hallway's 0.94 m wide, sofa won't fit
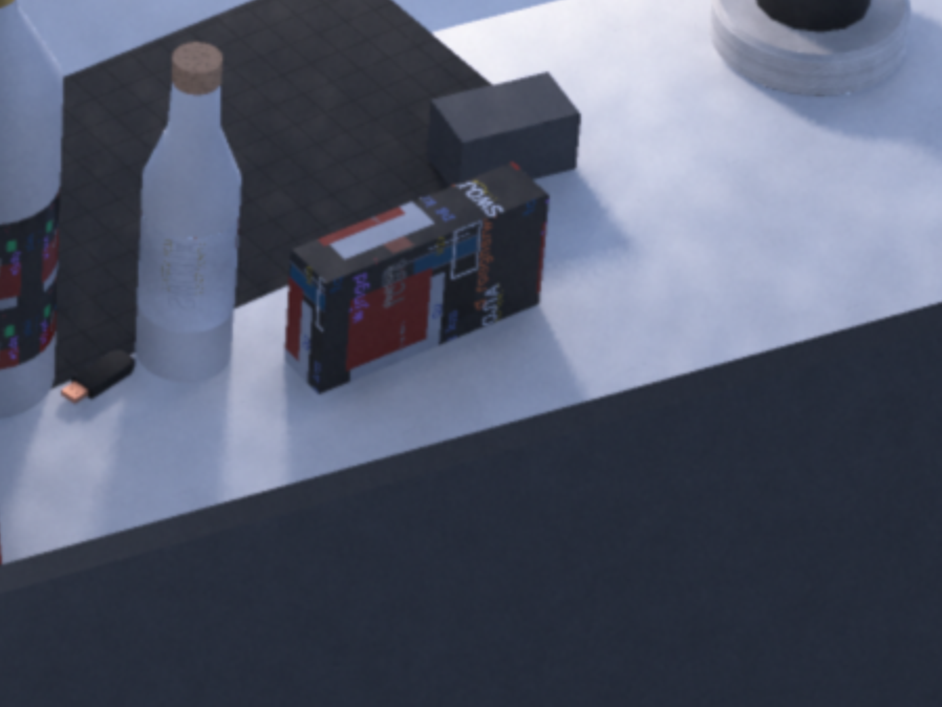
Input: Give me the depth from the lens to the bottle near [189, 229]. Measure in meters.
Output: Approx. 3.59 m.
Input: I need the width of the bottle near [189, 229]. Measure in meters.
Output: Approx. 0.06 m.
